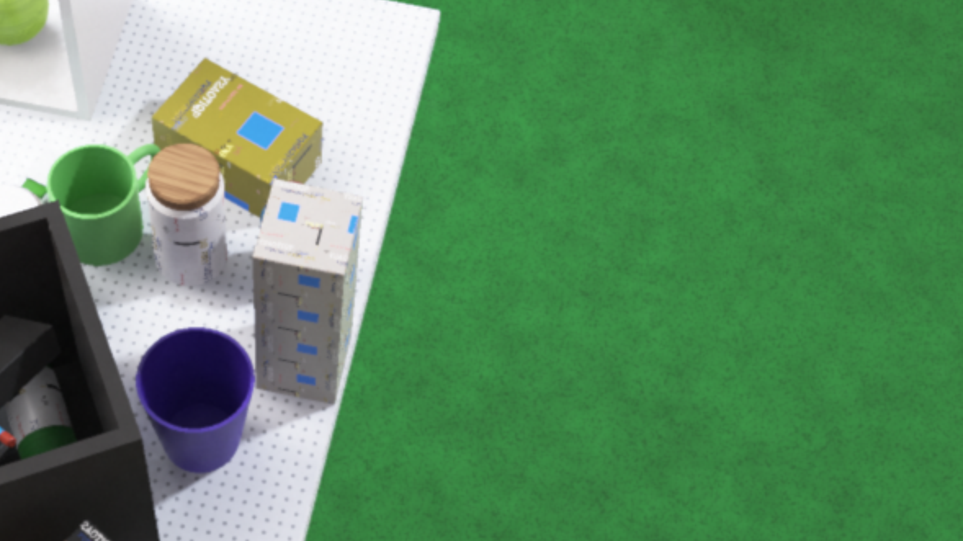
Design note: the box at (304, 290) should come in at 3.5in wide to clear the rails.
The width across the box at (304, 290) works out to 2.9in.
